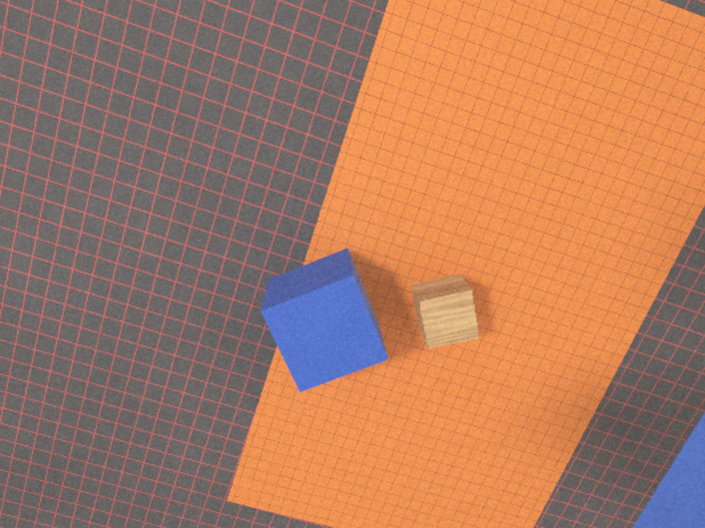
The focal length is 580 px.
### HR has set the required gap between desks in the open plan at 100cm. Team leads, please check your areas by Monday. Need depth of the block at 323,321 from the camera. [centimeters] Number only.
29.4

